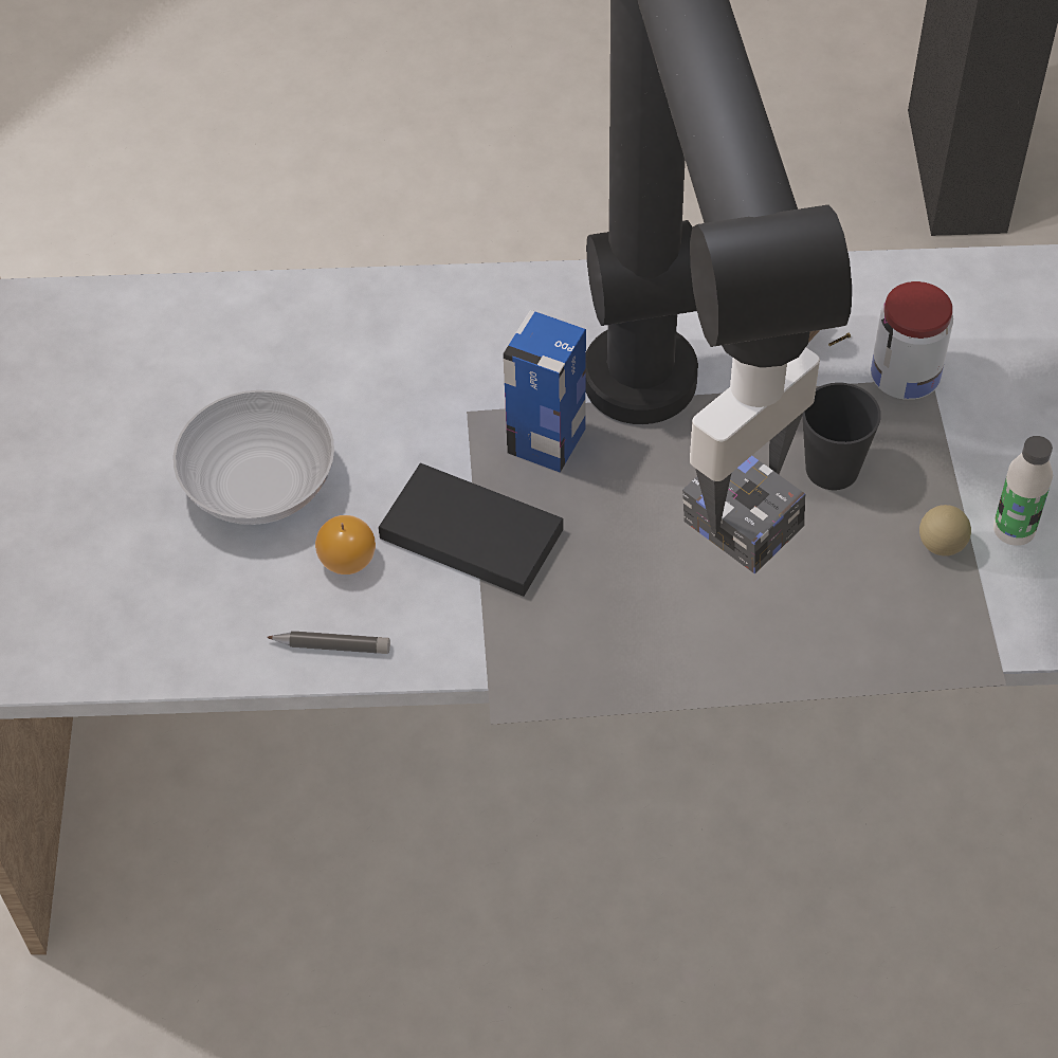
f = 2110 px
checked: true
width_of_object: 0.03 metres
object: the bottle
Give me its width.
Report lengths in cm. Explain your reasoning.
Physical span ≈ 3.0 cm (from the question)
No estimate is needed, so the answer is 3.0 cm.
